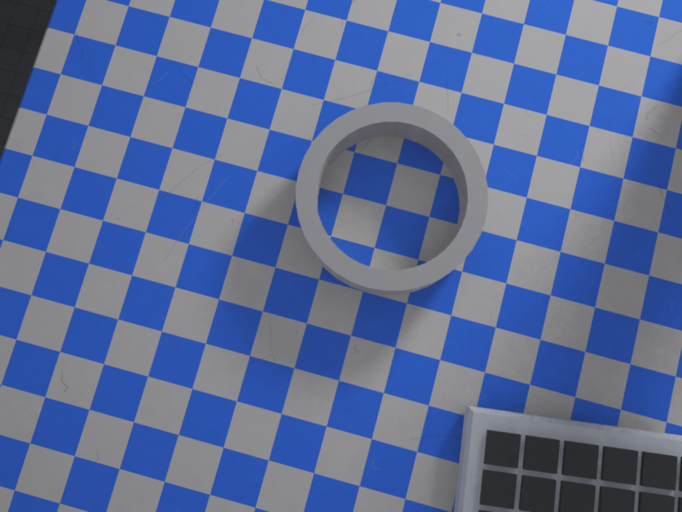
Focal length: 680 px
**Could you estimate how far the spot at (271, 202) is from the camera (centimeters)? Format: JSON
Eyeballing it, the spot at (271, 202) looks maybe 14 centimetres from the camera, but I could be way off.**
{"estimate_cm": 36.3}

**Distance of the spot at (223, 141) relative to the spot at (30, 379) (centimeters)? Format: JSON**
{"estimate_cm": 15.9}

